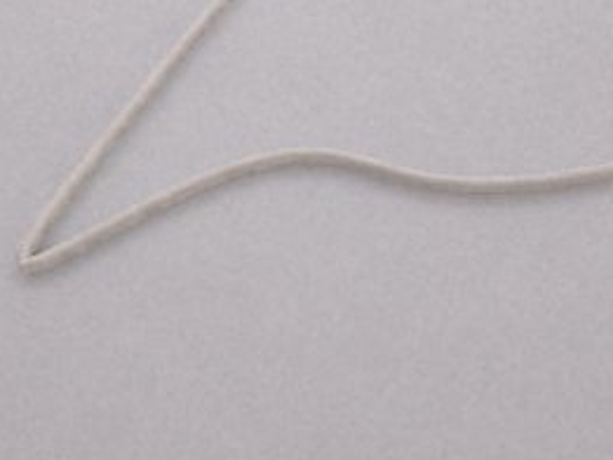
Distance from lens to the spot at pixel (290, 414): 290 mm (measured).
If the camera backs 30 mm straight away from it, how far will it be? 320 mm
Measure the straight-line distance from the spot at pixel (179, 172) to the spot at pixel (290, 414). 88 mm
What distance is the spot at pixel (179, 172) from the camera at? 340 mm
